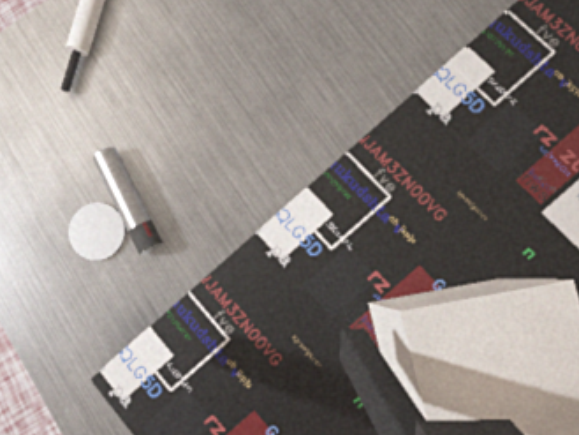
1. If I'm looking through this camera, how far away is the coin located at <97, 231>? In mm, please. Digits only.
210
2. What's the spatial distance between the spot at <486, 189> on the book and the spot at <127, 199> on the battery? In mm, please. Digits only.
126
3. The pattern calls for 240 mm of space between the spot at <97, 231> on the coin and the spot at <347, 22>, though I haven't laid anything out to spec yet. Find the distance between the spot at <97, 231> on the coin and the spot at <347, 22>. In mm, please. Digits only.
132
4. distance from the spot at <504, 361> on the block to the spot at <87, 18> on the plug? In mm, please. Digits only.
190
